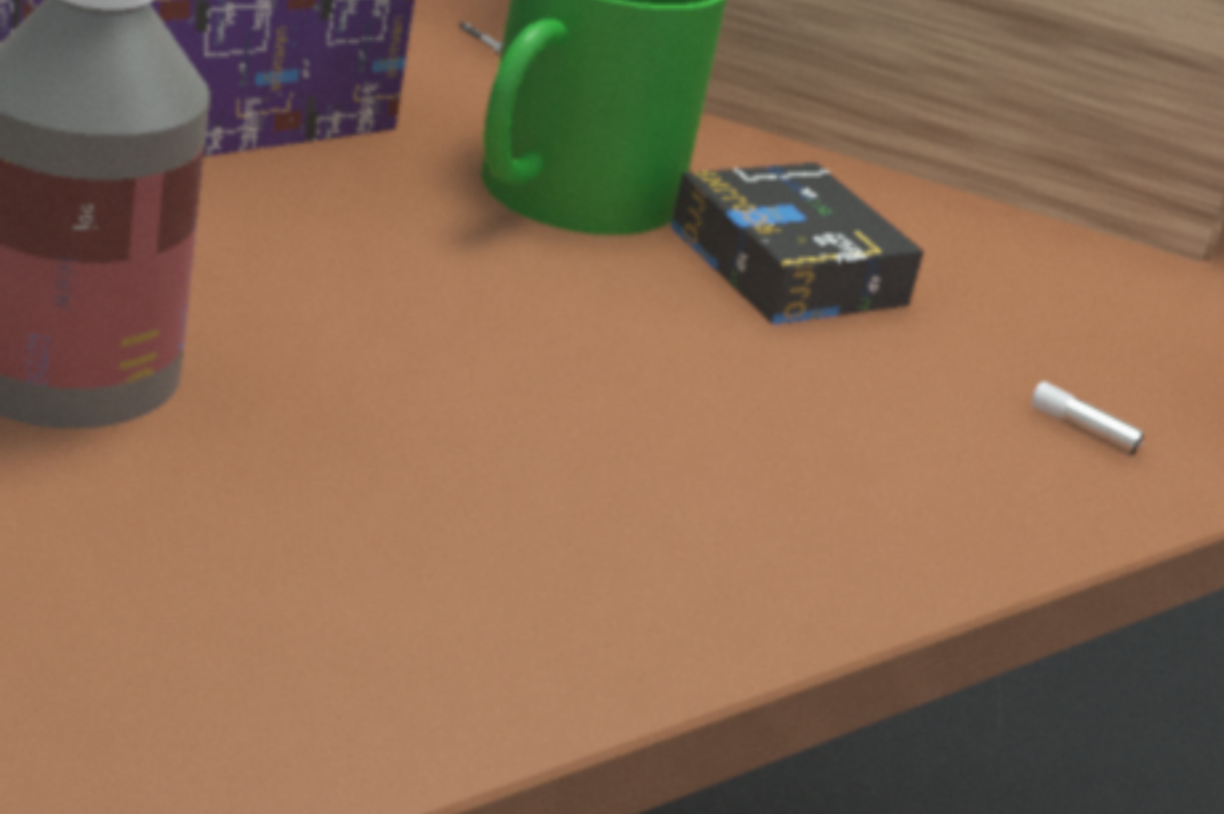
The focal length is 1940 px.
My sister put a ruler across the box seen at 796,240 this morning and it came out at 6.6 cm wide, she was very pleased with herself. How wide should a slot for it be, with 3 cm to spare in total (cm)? 9.6 cm
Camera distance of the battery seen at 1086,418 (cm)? 56.3 cm
